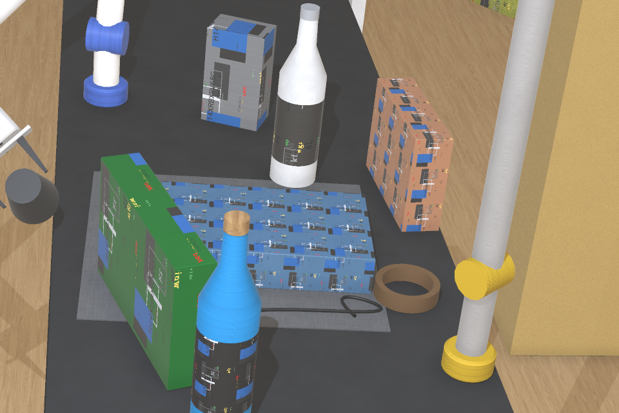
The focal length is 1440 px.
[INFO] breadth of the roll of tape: 0.09 m
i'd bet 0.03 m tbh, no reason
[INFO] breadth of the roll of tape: 0.09 m
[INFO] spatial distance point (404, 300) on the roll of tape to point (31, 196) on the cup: 0.55 m
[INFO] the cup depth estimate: 2.04 m
